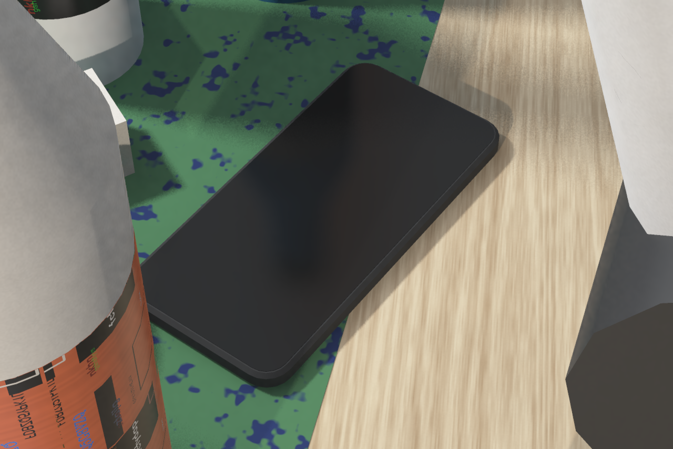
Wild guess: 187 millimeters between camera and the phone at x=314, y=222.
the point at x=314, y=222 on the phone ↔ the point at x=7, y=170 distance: 255 millimeters.
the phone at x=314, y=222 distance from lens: 556 millimeters.
